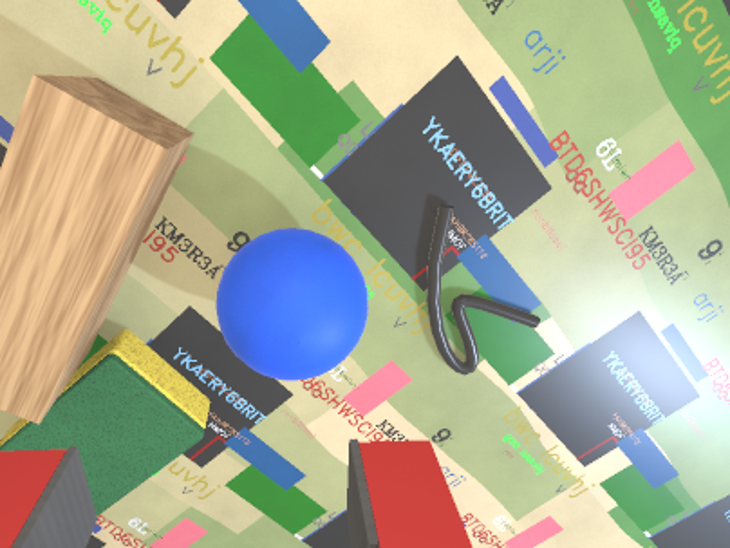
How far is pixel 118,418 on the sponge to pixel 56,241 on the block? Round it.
~0.1 m
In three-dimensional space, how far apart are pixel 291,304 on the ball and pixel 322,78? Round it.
~0.1 m
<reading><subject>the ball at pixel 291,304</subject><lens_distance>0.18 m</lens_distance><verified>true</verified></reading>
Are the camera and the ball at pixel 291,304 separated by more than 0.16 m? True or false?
True
